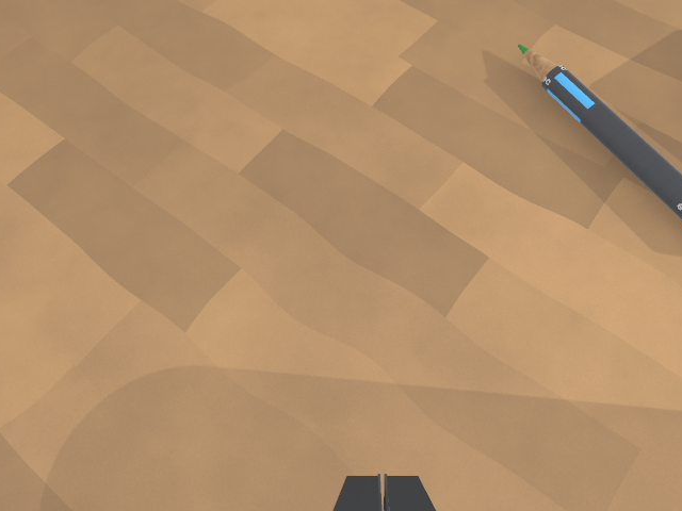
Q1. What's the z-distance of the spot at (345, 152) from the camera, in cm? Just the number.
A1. 33.1

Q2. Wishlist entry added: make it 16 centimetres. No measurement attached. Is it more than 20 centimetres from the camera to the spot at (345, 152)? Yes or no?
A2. yes

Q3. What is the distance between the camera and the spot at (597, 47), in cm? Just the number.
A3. 36.1

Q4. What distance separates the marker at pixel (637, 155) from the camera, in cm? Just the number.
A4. 30.8

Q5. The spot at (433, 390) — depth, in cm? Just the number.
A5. 26.9

